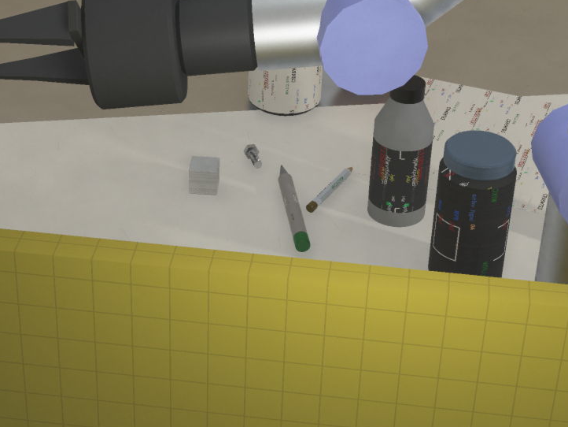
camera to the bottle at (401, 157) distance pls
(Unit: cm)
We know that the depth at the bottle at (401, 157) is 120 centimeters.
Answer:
120
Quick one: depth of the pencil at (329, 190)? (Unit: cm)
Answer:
127.1
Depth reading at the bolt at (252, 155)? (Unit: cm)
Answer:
131.2
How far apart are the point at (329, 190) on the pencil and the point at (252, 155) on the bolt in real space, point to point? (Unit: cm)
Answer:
8.6
